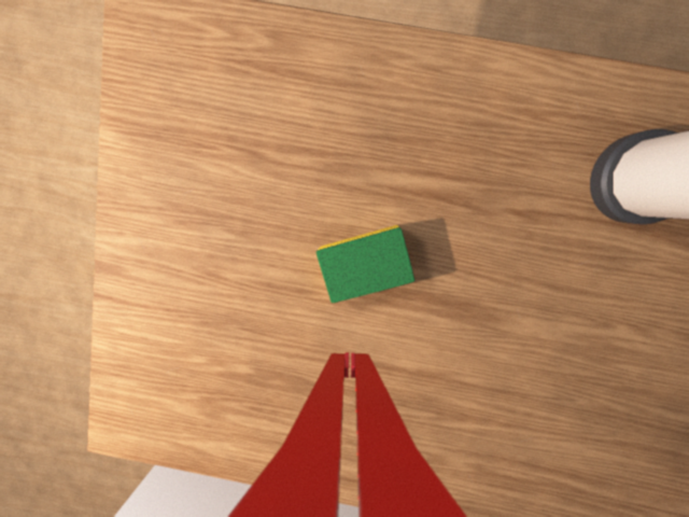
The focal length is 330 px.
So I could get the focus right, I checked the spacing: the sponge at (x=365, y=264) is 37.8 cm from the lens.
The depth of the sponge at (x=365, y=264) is 37.8 cm.
